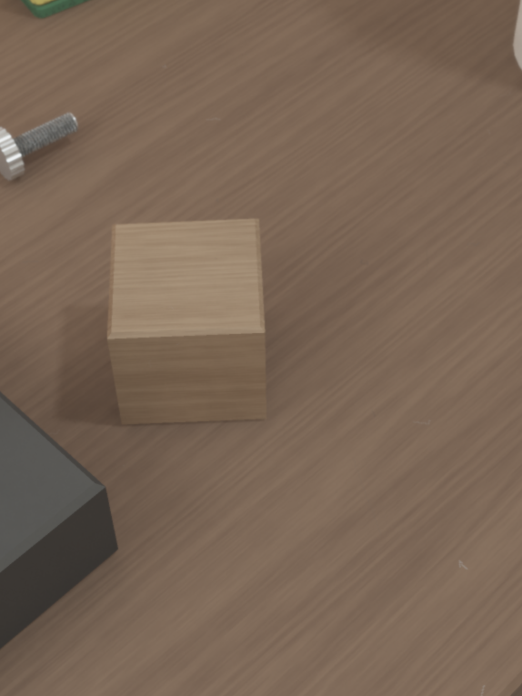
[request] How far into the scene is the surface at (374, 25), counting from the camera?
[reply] That's 529 mm.
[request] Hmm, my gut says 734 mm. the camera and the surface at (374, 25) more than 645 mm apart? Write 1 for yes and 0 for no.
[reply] 0
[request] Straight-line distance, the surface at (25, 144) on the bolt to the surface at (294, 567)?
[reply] The distance is about 194 mm.
